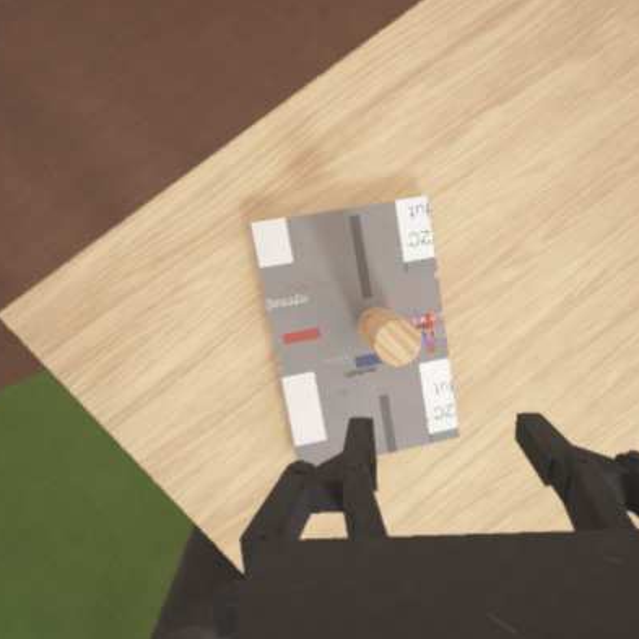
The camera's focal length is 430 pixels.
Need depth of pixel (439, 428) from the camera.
15.1 inches

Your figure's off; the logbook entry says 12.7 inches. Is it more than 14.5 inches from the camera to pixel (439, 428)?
no

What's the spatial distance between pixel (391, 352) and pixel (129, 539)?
22.8 inches

